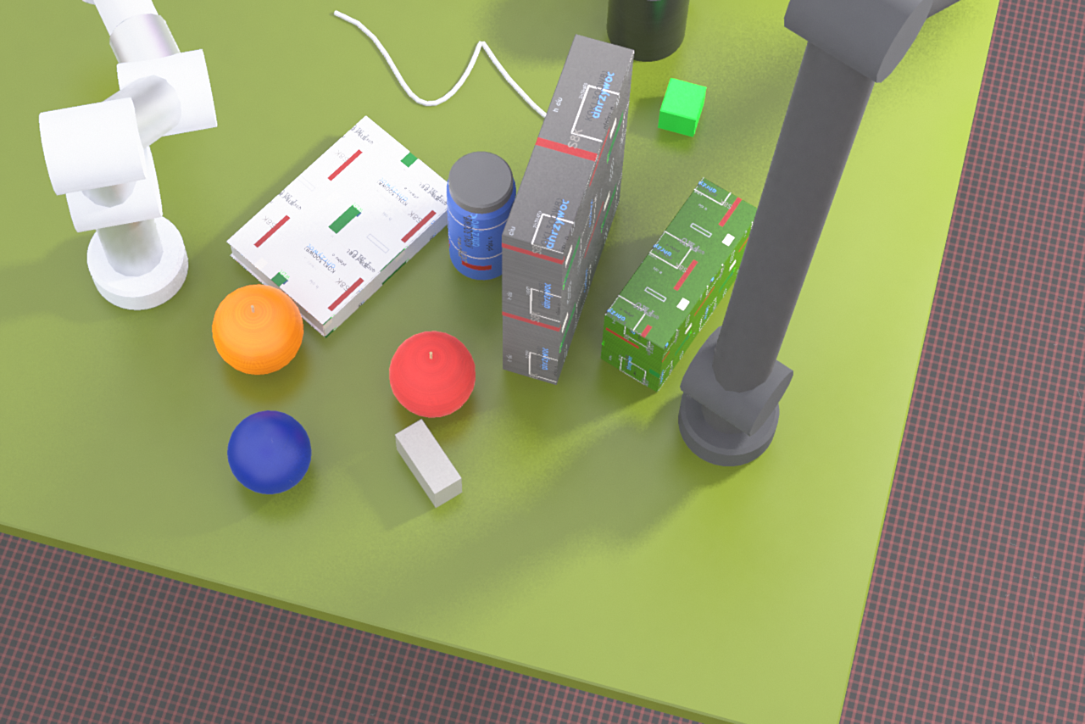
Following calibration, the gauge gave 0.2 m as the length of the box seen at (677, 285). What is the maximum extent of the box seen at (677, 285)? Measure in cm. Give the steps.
Physical size = 20.0 cm, as given
So the length is 20.0 cm.
